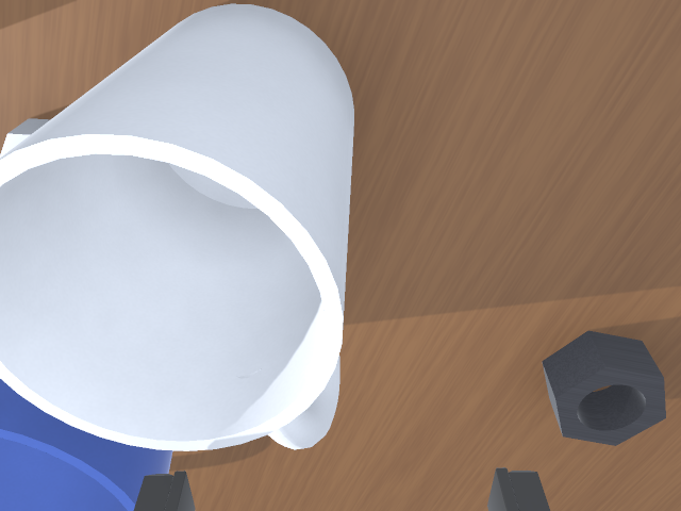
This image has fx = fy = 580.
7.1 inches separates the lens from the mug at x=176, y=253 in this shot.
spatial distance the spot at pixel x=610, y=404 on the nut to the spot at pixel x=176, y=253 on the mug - 7.8 inches
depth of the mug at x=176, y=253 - 7.1 inches
